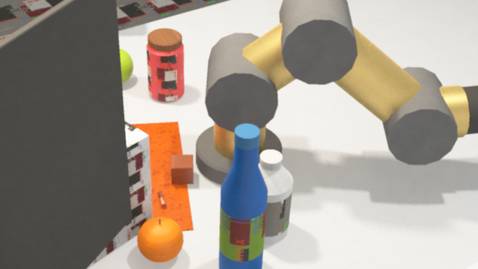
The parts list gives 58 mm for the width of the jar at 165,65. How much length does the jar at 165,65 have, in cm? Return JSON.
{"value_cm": 11.9}
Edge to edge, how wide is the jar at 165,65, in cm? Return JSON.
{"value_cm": 5.8}
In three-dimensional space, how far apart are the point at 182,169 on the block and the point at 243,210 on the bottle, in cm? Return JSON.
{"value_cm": 22.1}
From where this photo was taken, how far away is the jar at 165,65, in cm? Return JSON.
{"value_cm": 119.9}
